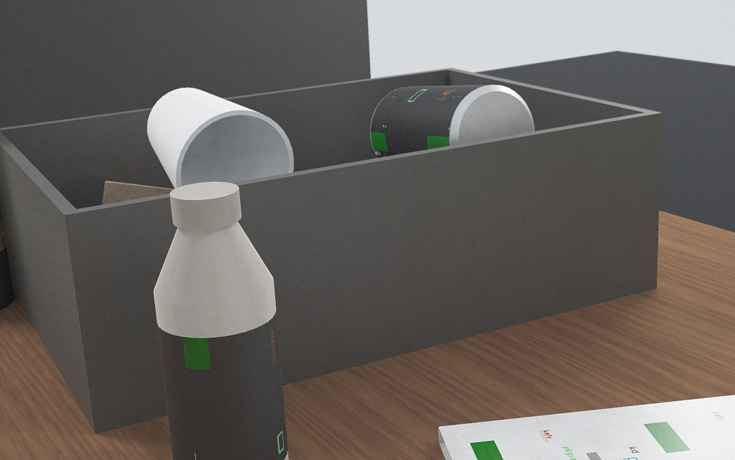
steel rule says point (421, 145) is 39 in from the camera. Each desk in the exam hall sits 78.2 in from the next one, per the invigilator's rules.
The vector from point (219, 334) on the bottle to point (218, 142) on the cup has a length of 16.4 in.
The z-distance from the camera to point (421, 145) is 39 in.
